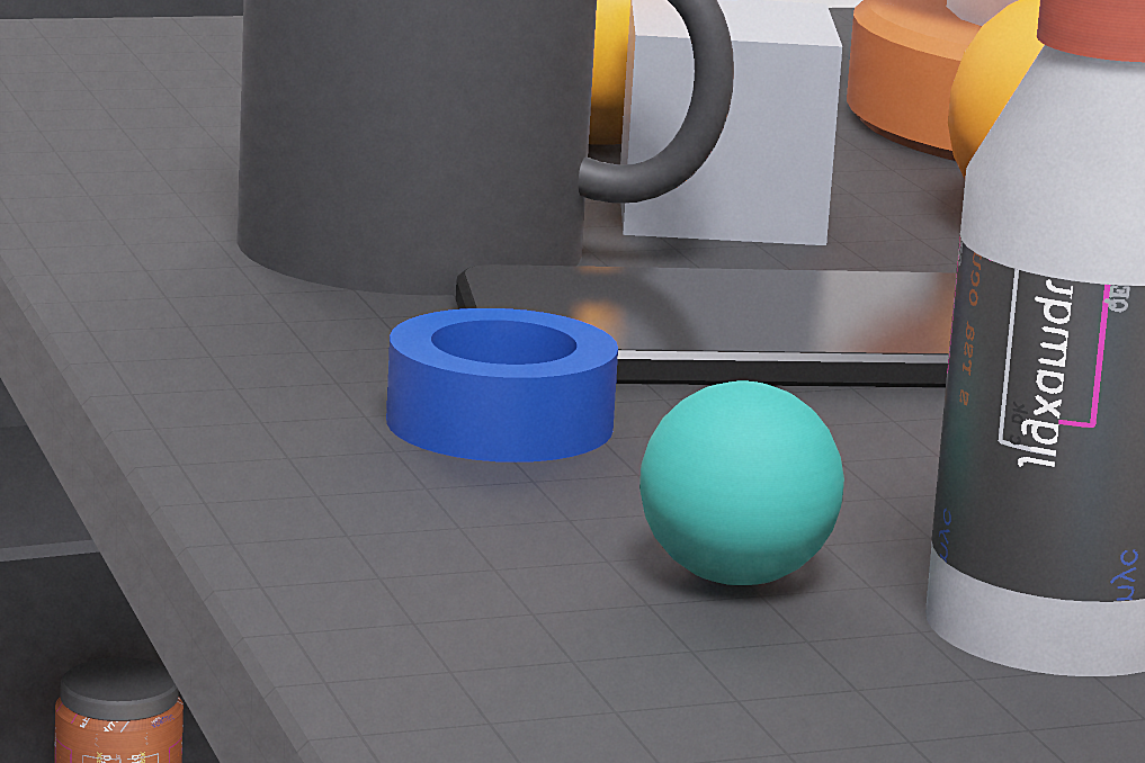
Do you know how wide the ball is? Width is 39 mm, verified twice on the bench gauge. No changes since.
That's given as 39 mm.
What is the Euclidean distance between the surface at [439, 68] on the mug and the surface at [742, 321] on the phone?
Straight line: 96 mm.
